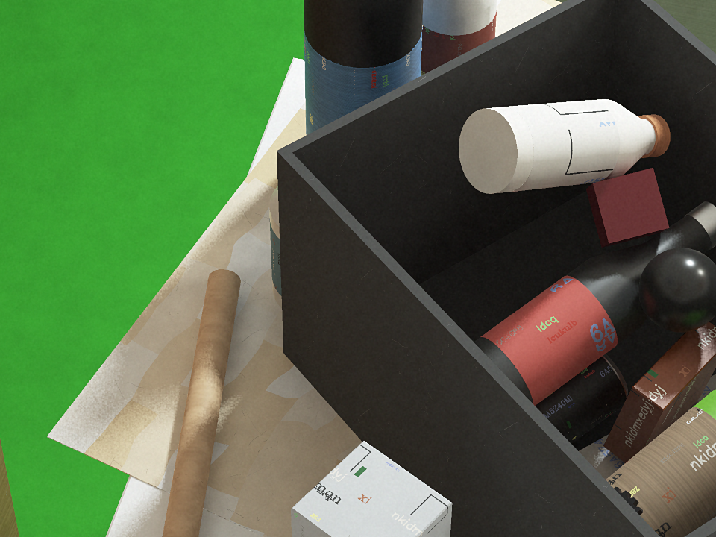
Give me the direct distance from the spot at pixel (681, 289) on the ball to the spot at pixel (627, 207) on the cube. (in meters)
0.07 meters
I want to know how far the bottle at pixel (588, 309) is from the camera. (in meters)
1.58 meters
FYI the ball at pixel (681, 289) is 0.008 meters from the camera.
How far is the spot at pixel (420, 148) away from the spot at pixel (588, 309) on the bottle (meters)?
0.17 meters
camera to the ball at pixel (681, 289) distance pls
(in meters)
About 1.55 meters, going by the photo. Is 0.008 meters a typo?
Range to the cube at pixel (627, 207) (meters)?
1.59 meters
